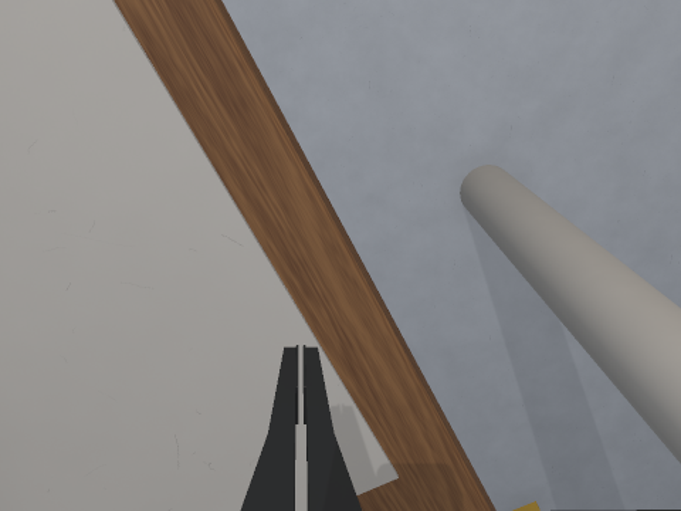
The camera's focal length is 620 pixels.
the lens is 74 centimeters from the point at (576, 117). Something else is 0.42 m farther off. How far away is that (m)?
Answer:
1.16 m.
